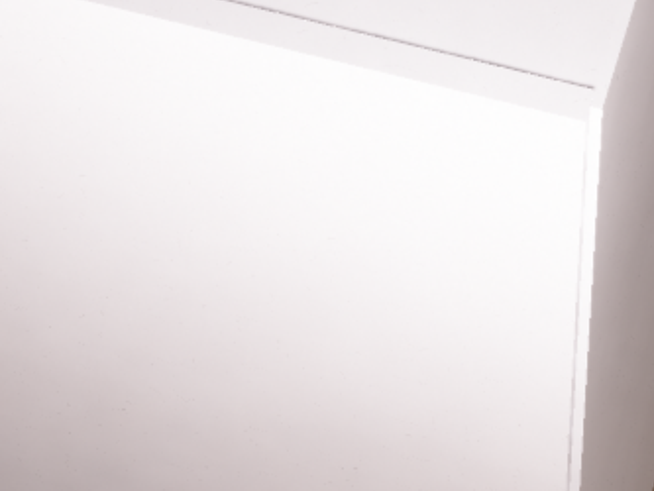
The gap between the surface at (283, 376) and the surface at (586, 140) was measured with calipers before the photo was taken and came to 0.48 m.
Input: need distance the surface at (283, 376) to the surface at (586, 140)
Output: Taking depth into account, the surface at (283, 376) and the surface at (586, 140) are 0.48 m apart.
